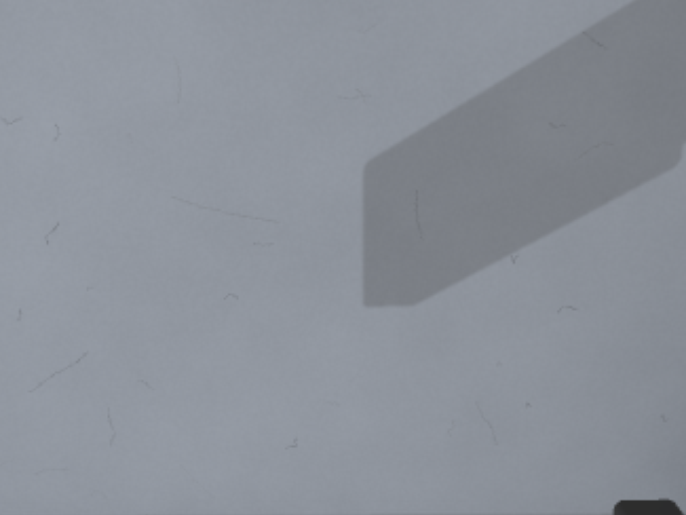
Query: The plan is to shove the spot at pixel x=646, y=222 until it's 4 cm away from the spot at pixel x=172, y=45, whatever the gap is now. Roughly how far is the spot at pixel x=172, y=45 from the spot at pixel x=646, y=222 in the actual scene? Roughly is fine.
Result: 9 cm.
